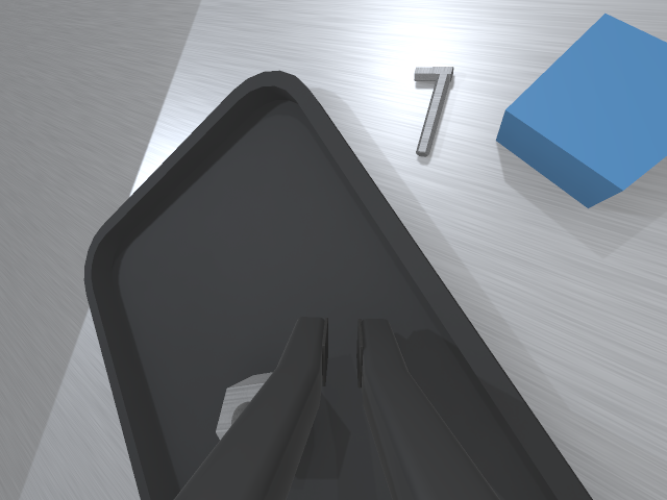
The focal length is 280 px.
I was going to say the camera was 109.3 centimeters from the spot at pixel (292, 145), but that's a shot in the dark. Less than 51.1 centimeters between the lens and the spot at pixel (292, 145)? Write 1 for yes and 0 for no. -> 1
